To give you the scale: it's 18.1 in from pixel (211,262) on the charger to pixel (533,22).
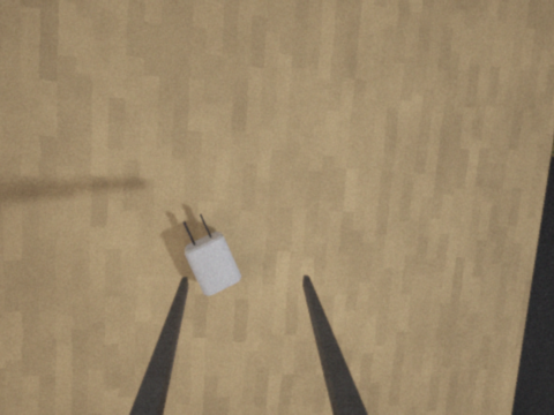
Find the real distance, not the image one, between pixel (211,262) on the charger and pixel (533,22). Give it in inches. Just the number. 18.1
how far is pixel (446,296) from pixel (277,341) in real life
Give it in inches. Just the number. 8.5
